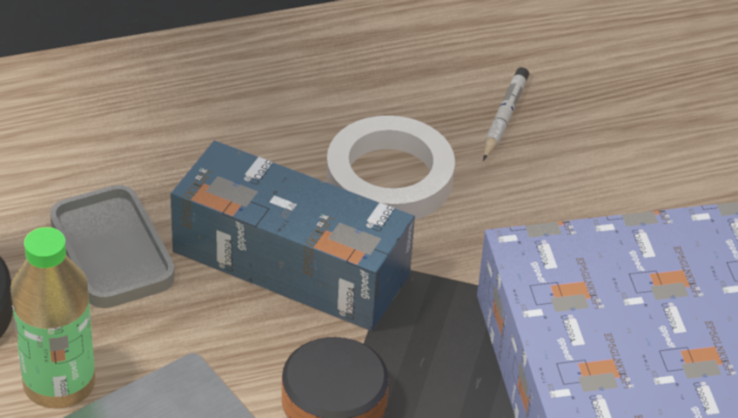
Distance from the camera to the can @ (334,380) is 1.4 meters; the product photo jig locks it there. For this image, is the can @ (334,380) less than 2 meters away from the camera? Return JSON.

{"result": true}

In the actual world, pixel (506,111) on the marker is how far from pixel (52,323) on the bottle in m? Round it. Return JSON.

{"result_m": 0.5}

